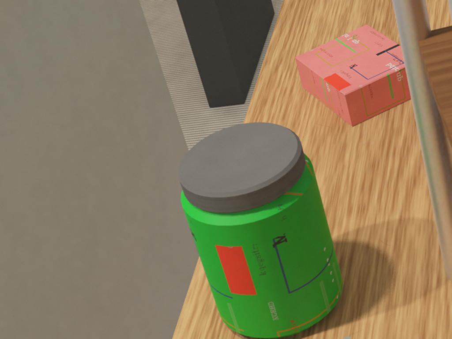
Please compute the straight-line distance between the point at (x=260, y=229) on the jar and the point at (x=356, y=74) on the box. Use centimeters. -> 27.1 centimetres.
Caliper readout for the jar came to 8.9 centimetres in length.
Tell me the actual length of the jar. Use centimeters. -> 8.9 centimetres.
